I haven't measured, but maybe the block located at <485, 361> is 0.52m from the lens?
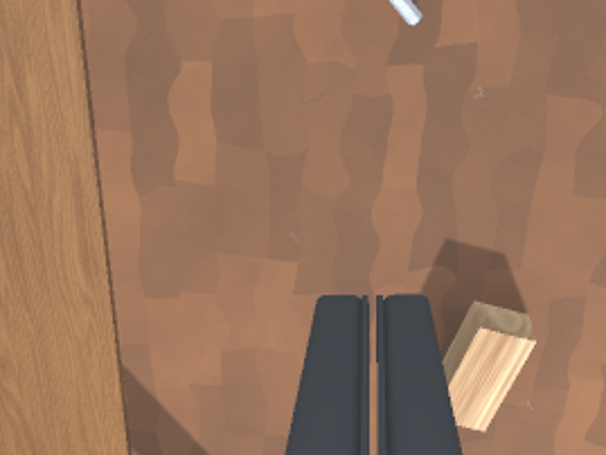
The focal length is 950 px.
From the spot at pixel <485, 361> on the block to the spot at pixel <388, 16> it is 0.142m.
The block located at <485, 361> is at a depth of 0.369m.
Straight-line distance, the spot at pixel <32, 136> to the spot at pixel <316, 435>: 1.356m.
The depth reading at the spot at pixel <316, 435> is 0.089m.
